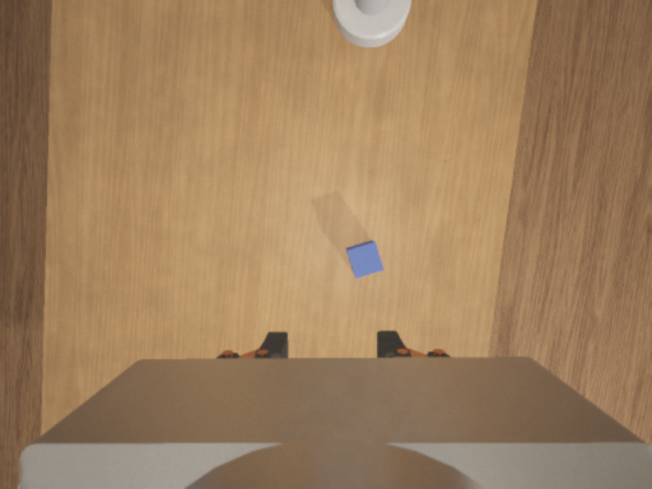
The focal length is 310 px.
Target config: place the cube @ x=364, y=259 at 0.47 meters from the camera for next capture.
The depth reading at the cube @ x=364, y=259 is 0.358 meters.
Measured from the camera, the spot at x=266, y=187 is 0.388 meters away.
